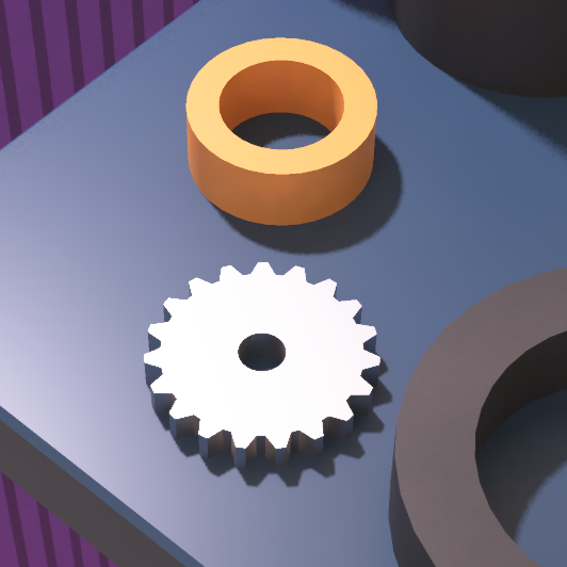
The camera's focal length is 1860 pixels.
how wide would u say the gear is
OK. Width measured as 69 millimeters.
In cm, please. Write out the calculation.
True span ≈ 6.9 cm (given)
No estimate is needed, so the answer is 6.9 cm.
